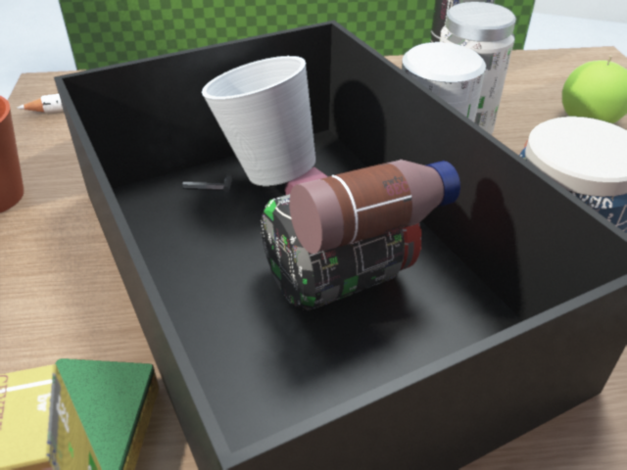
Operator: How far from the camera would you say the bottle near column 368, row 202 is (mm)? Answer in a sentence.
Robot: The camera is separated from the bottle near column 368, row 202 by 380mm.
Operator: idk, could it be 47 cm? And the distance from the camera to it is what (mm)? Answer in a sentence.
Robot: Seen from the camera, the bottle near column 368, row 202 lies at a depth of 380mm.
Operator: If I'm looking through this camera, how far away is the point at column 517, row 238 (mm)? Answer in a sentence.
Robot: The distance from the camera to the point at column 517, row 238 is 437mm.
